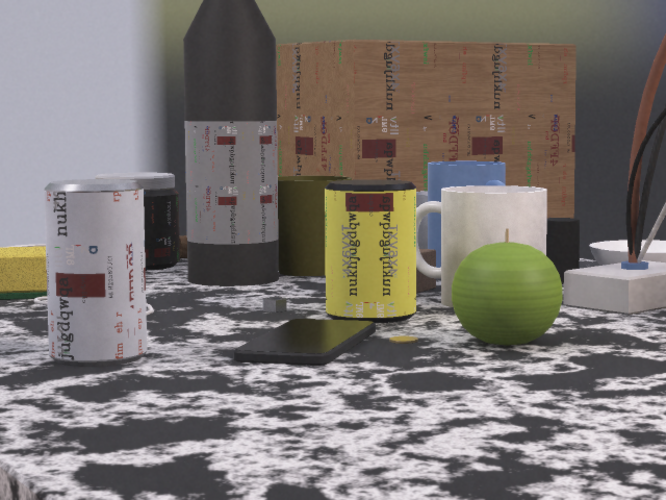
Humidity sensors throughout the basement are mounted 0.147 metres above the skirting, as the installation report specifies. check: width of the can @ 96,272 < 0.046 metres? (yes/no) No.
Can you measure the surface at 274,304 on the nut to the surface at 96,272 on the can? 0.259 metres.
